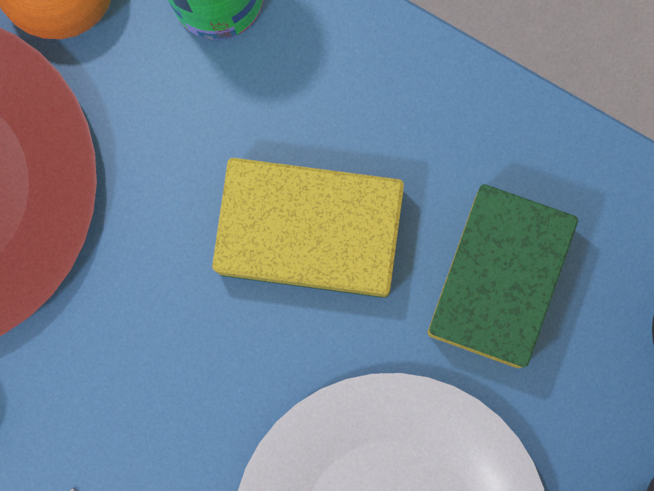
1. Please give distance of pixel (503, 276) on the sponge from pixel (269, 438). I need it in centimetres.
Roughly 15.3 cm
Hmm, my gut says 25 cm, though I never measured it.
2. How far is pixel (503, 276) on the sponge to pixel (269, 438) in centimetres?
Roughly 15.3 cm
